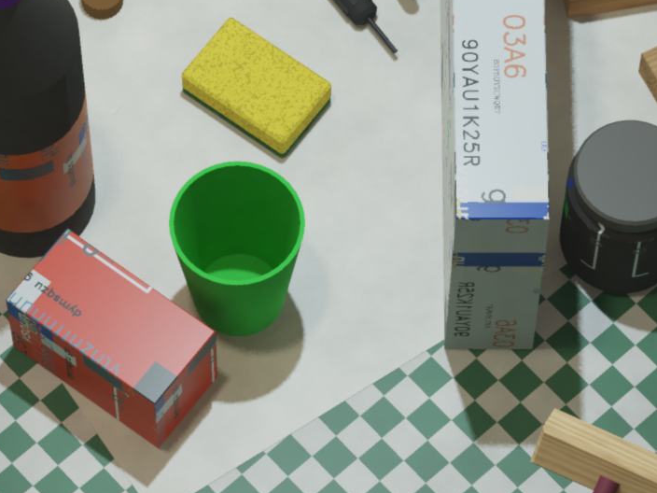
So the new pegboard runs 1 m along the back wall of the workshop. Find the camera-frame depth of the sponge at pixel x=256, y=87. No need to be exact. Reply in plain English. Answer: Around 2.7 m.
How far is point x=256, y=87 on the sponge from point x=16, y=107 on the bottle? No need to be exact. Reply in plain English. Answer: About 0.3 m apart.
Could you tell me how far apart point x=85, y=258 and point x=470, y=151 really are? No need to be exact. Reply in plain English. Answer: My estimate is 0.3 m.
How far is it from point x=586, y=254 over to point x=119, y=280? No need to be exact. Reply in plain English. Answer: Around 0.3 m, point to point.
